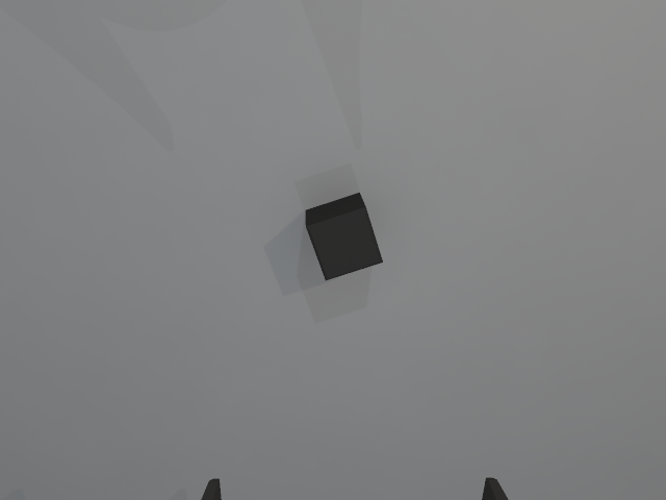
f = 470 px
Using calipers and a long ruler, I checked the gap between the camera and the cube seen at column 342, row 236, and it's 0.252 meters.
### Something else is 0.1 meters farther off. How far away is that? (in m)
0.352 meters

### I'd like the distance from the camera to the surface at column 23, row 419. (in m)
0.323 meters

